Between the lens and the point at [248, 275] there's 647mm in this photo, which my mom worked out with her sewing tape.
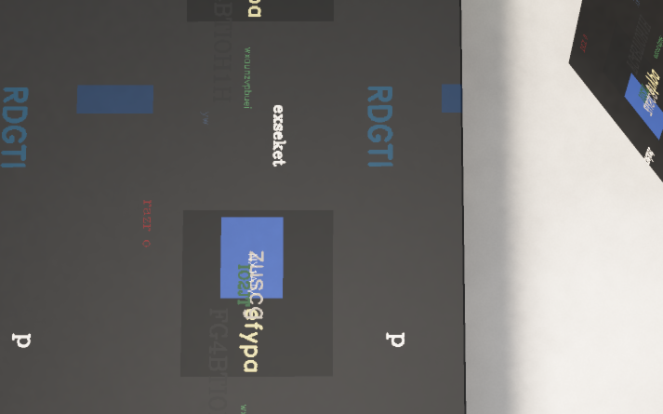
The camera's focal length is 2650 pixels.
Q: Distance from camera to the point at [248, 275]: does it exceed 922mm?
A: No.
